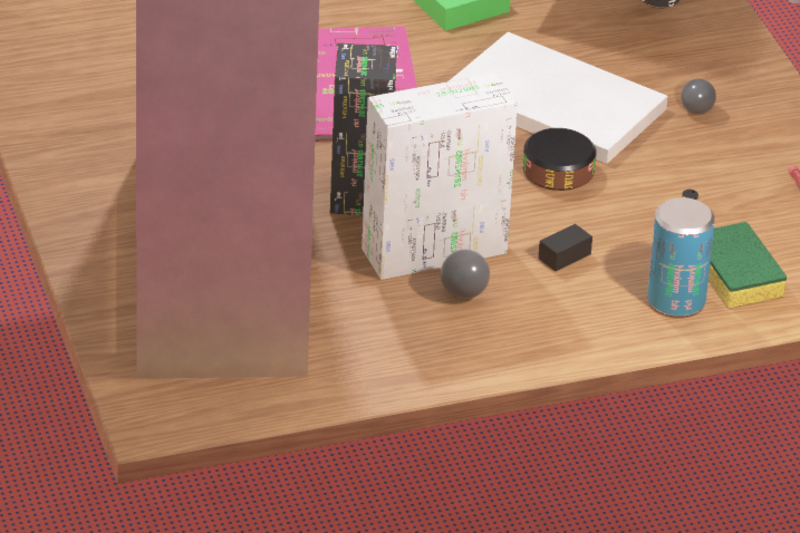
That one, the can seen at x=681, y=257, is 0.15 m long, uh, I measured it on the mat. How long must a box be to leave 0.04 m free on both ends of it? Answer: 0.23 m
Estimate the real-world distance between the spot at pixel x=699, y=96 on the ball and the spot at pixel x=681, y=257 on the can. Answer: 0.44 m
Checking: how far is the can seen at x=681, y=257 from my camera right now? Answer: 4.44 m
